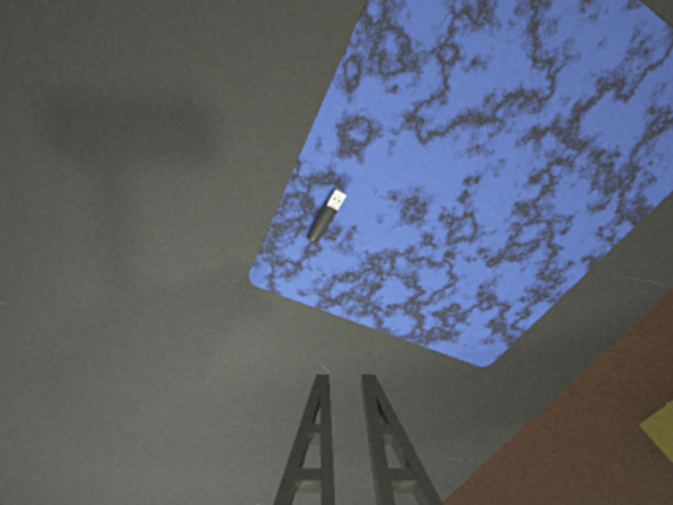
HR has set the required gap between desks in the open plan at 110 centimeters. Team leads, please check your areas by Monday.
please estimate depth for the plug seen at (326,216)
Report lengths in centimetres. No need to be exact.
Roughly 25 centimeters

